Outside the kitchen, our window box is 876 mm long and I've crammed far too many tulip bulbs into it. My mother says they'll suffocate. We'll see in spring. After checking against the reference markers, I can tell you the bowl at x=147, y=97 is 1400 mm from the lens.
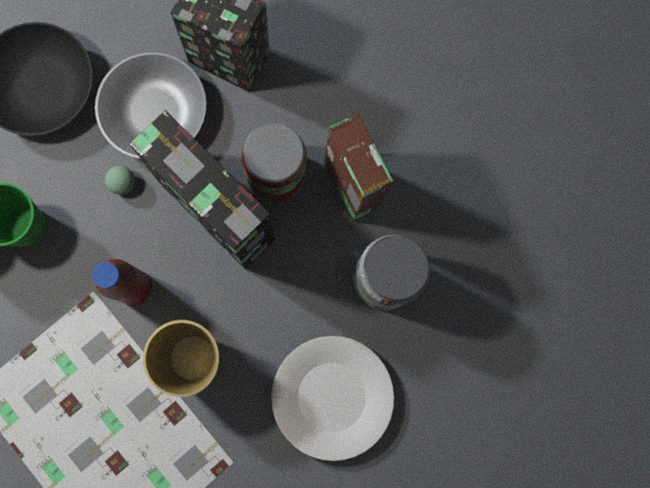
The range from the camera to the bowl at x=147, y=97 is 1400 mm.
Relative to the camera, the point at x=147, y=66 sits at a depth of 1388 mm.
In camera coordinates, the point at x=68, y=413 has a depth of 1317 mm.
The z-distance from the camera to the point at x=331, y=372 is 1340 mm.
